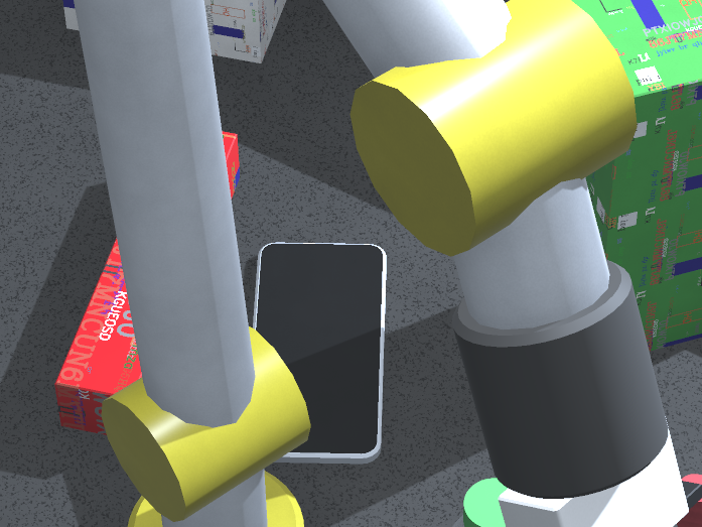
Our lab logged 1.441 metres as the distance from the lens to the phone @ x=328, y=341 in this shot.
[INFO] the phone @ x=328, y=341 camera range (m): 1.441
